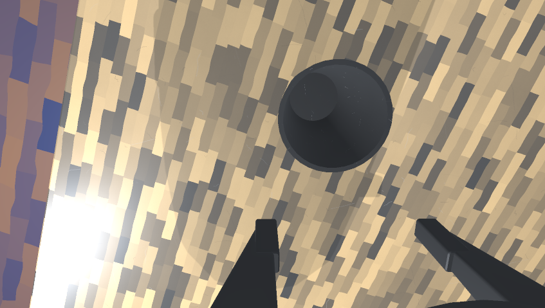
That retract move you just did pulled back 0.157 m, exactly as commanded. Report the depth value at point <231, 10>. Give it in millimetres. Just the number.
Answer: 260
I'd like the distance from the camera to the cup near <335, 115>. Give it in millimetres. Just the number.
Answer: 270
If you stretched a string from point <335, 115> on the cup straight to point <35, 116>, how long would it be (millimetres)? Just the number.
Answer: 945
